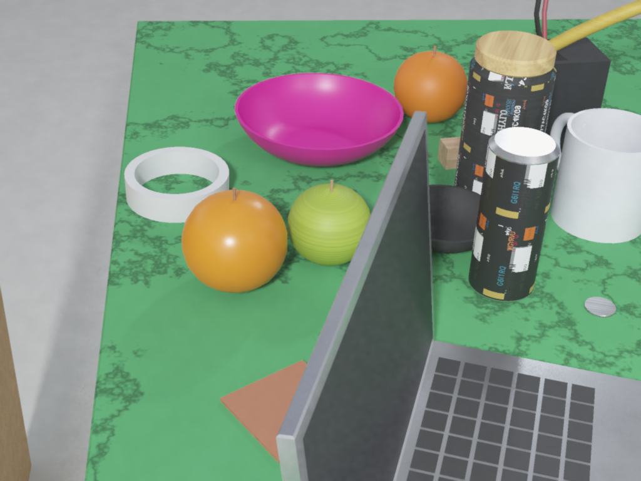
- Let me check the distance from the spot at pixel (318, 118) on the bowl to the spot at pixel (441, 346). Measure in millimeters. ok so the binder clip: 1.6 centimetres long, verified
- 377 millimetres
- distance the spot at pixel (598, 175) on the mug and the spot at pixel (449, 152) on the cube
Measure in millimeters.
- 165 millimetres
